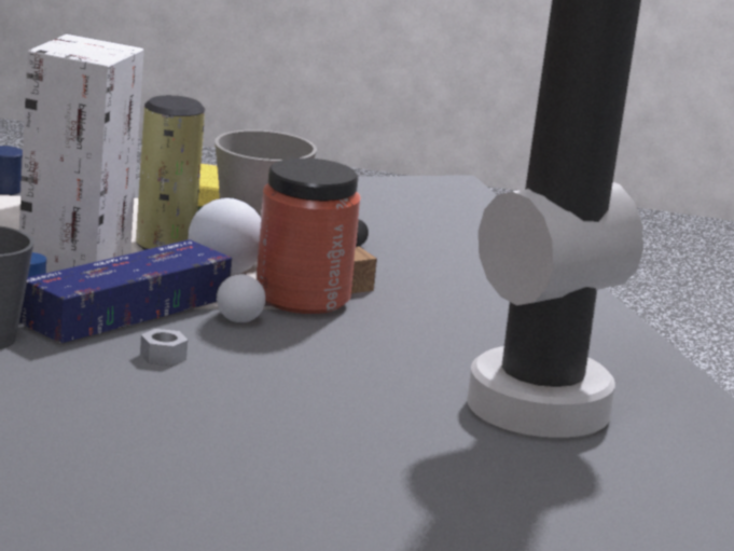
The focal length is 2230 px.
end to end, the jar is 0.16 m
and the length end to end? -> The span of the jar along its longest direction is 0.16 m.
